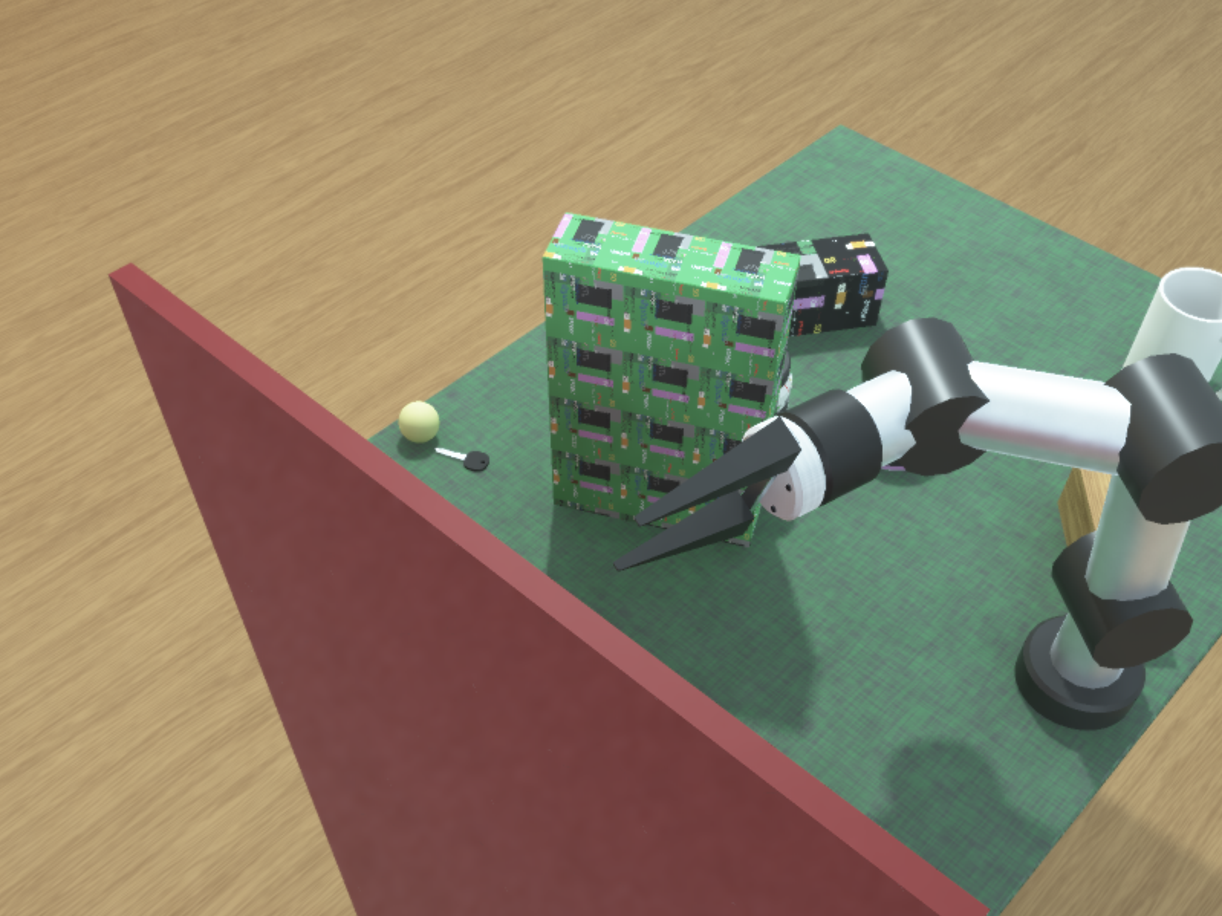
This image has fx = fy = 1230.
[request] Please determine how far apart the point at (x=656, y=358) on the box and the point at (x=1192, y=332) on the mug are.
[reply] 21.9 in
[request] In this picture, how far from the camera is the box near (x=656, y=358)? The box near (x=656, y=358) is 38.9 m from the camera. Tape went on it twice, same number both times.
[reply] It looks closer to 38.9 in, so I'd double-check that 38.9 m.
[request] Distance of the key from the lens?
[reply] 47.1 in
